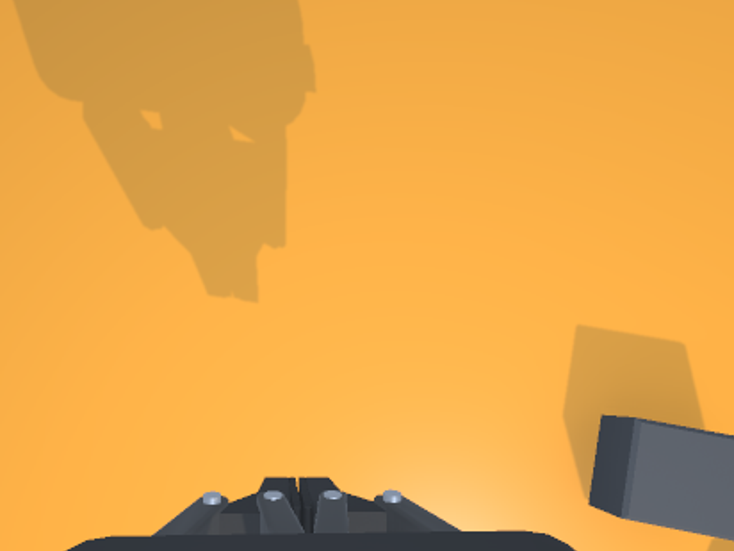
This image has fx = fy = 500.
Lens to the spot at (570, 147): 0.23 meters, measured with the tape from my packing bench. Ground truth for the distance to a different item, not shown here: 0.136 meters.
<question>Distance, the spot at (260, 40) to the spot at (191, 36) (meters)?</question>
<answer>0.031</answer>
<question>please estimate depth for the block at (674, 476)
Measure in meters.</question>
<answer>0.179</answer>
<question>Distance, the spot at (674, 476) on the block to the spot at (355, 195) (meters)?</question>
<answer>0.152</answer>
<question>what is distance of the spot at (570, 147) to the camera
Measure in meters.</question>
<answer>0.23</answer>
